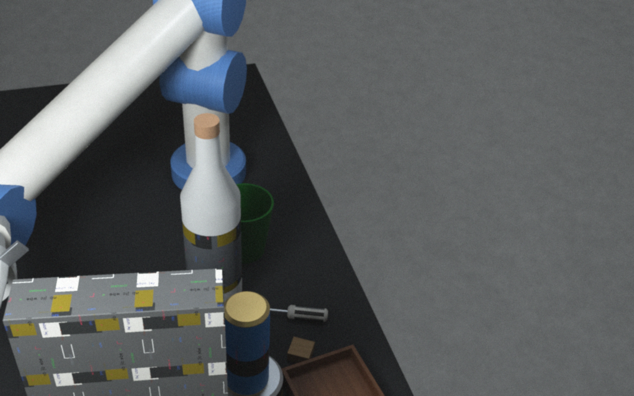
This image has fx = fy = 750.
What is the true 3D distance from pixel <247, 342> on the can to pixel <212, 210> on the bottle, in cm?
About 17.9 centimeters
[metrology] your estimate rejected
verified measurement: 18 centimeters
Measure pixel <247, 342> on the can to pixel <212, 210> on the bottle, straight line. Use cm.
18 centimeters
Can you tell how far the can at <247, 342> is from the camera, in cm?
About 84.5 centimeters
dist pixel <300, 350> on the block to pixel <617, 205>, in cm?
About 188.3 centimeters
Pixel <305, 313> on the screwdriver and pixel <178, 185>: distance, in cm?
About 35.5 centimeters
